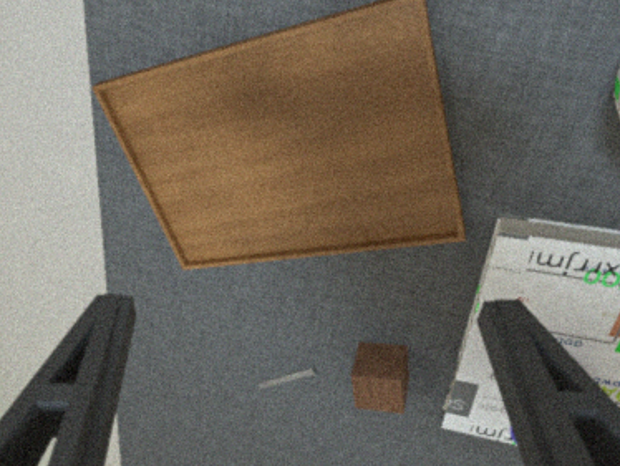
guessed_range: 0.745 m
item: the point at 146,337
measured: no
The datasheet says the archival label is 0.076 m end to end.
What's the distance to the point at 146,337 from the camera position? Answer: 0.589 m.
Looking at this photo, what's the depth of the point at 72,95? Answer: I'd say 1.367 m.
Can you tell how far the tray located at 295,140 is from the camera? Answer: Maybe 0.42 m.
